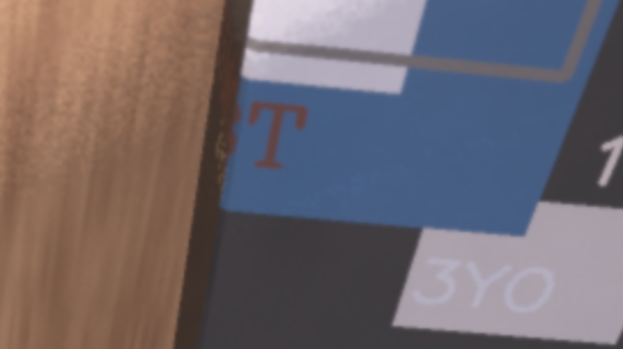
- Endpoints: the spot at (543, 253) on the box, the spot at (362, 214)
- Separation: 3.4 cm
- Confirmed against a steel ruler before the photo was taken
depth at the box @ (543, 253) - 16.5 cm
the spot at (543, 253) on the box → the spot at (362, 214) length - 3.4 cm
